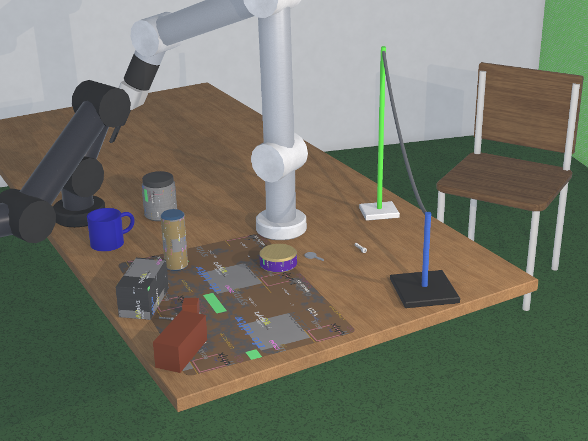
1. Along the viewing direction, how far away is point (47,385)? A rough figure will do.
3.3 m
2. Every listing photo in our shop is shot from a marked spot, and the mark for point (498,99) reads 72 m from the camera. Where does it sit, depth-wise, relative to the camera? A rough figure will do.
It looks closer to 3.9 m, so I'd double-check that 72 m.
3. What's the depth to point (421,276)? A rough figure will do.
2.1 m
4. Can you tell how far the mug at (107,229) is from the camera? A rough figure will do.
2.2 m
